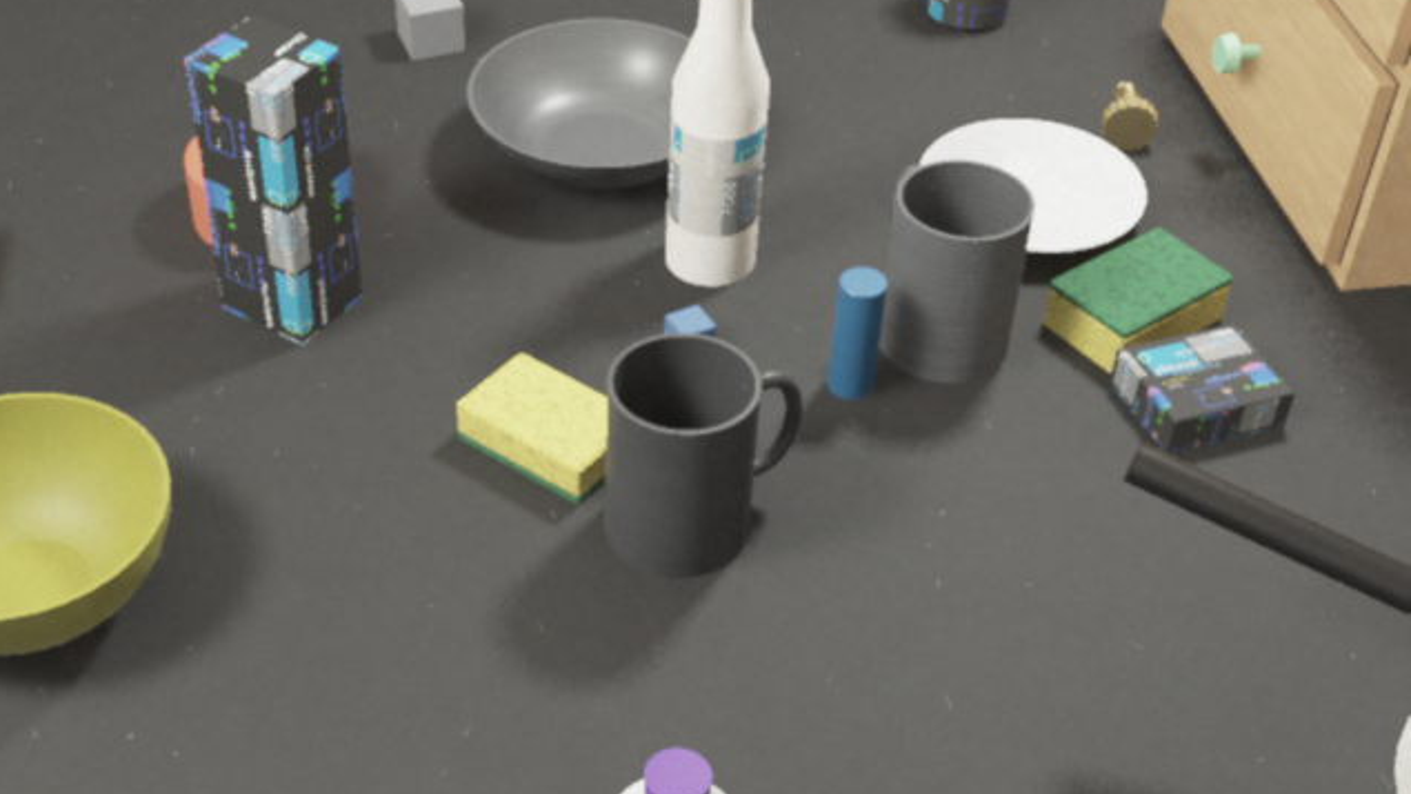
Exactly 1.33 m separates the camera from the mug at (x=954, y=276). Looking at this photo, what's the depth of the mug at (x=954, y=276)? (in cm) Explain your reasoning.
Distance from the camera = 133.0 cm (from the question)
There's nothing to calculate: the depth is 133.0 cm.
